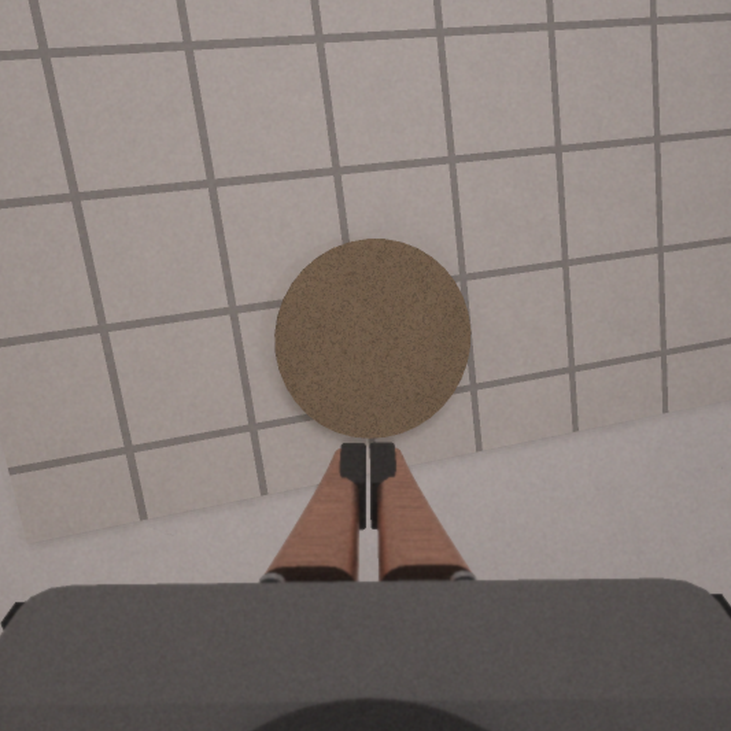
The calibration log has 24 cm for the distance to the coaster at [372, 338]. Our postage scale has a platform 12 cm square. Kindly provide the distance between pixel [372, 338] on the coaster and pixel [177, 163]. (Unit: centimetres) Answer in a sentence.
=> The direct distance between pixel [372, 338] on the coaster and pixel [177, 163] works out to 10 cm.
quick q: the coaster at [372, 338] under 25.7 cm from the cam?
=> yes
